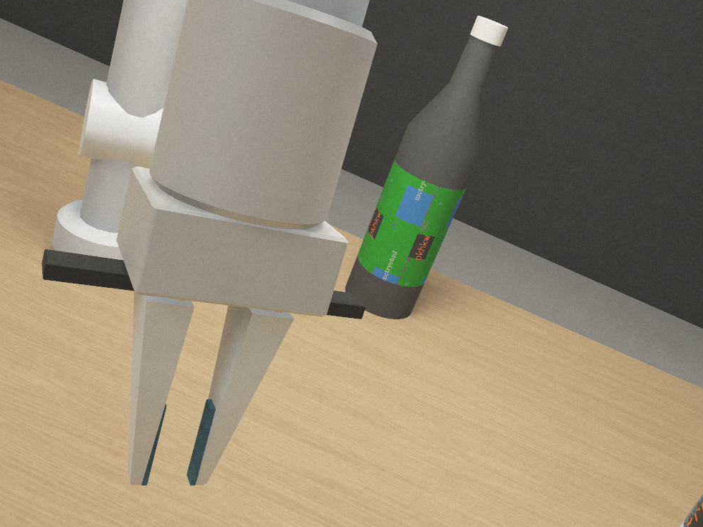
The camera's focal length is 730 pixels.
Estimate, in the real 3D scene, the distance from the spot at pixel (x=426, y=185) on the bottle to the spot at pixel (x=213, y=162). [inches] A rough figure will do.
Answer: 19 inches.
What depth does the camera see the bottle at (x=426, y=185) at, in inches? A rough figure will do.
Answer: 27 inches.
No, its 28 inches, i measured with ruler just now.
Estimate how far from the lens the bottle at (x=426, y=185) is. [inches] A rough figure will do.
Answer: 28 inches.
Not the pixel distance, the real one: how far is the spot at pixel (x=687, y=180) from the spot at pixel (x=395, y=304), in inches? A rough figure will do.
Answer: 109 inches.
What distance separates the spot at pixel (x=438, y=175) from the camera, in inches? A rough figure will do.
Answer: 28 inches.
